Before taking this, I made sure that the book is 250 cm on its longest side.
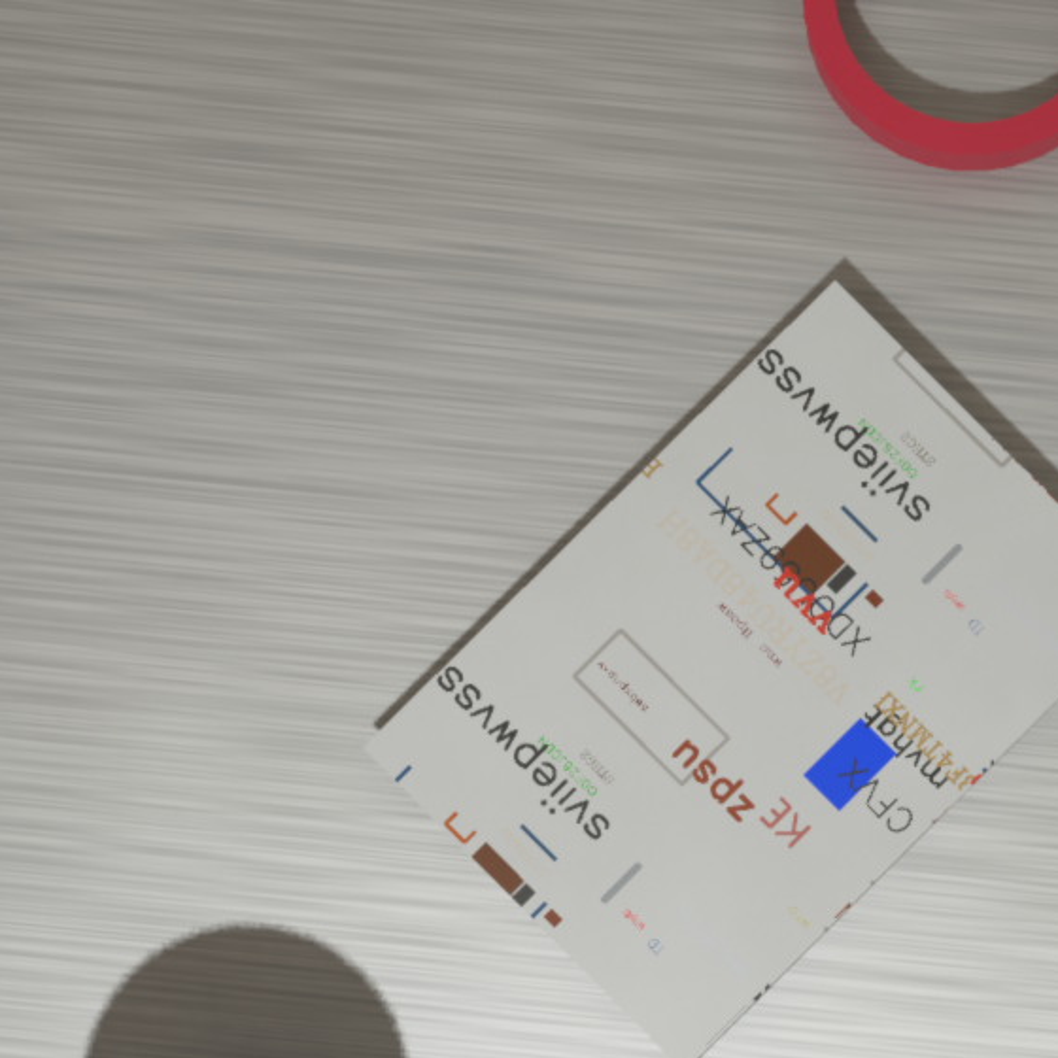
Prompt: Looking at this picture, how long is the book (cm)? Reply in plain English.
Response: It looks closer to 18.1 cm, so I'd double-check that 250 cm.

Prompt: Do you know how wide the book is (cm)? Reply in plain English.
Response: 12.4 cm wide.

